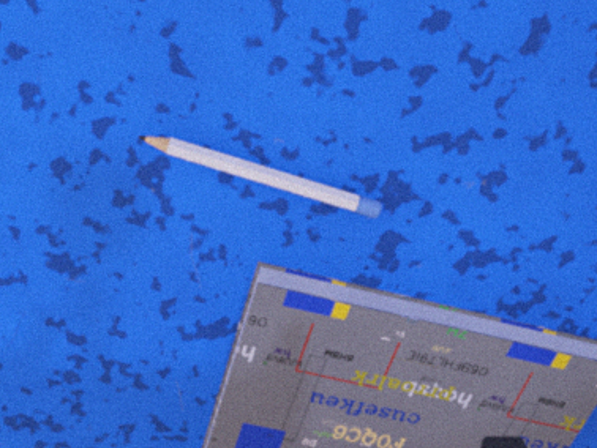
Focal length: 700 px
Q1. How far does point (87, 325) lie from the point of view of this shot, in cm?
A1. 32

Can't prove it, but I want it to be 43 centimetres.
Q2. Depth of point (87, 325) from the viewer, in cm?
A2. 32

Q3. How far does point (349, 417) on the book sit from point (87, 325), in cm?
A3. 13

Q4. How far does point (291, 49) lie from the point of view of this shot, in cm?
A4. 26.8

